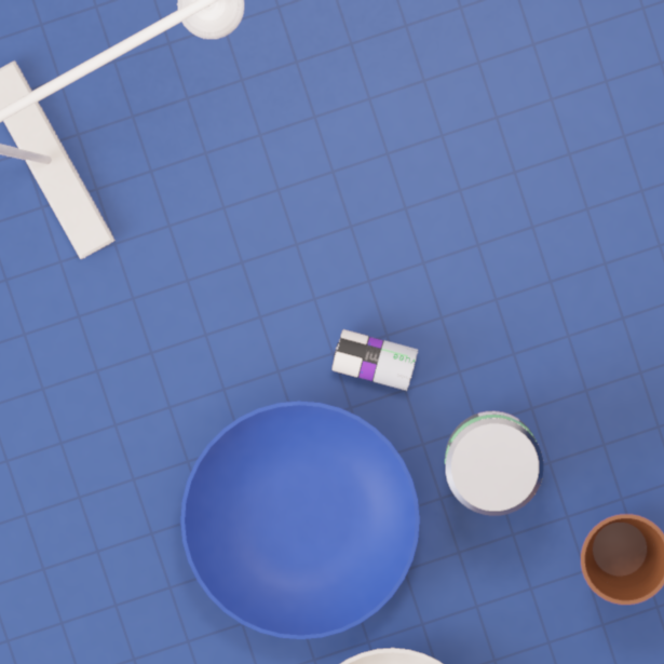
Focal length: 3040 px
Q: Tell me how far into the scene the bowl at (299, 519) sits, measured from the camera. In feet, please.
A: 7.9 ft.
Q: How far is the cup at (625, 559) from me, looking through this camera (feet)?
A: 7.9 ft.
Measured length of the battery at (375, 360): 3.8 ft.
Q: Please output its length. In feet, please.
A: About 0.2 ft, going by the photo. Is 3.8 ft a typo?
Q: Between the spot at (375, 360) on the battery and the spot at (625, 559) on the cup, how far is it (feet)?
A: 0.8 ft.
